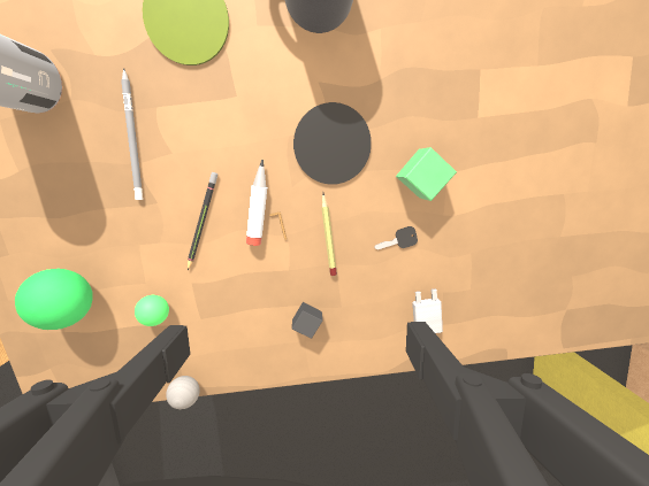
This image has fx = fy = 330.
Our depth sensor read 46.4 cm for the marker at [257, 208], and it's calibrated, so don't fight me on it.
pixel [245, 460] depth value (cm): 176.1
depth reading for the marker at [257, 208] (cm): 46.4
